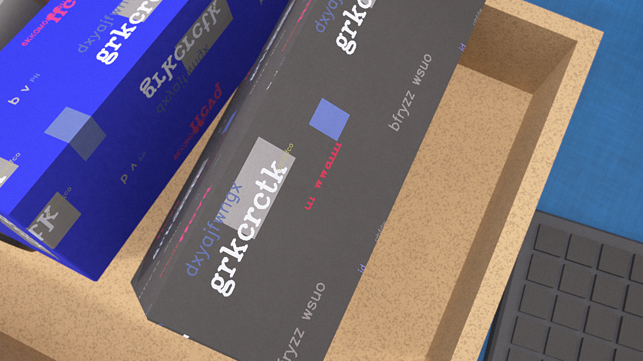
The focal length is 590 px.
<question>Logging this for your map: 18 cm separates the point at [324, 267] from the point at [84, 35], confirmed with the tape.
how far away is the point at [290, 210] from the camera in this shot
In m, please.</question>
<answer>0.244 m</answer>
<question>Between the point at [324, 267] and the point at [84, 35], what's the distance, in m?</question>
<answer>0.18 m</answer>
